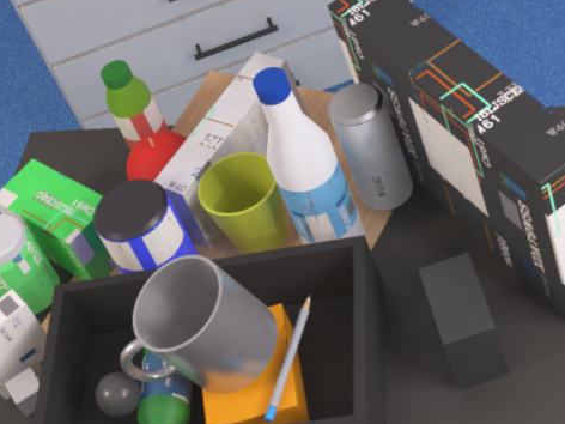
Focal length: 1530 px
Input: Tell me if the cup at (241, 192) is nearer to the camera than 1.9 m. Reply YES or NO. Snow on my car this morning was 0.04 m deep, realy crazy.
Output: YES
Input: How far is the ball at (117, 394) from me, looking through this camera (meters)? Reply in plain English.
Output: The range from the camera to the ball at (117, 394) is 1.36 m.
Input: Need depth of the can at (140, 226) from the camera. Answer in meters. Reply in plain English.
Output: The range from the camera to the can at (140, 226) is 1.42 m.
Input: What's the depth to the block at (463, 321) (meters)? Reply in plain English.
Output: The camera sees the block at (463, 321) at a depth of 1.3 m.
